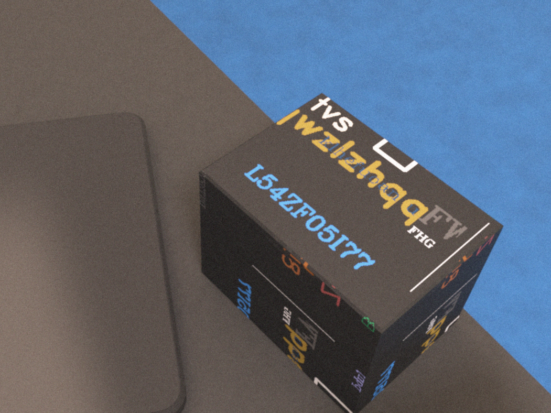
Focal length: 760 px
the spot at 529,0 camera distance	170 cm
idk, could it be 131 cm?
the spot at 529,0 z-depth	170 cm
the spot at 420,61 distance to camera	155 cm
